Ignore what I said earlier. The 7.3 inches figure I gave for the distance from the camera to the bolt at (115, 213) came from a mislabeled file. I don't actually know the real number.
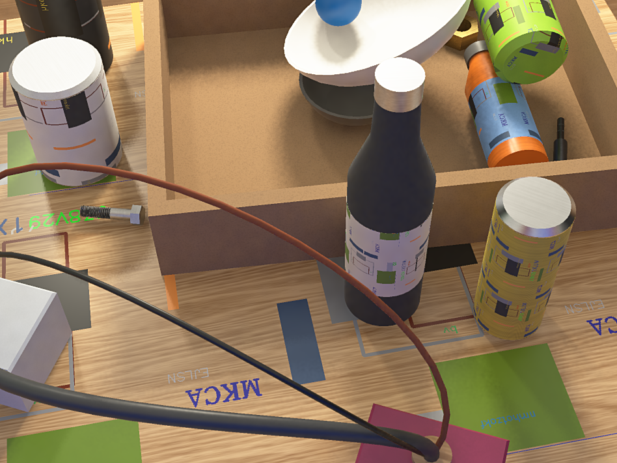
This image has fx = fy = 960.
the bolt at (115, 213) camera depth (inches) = 31.5
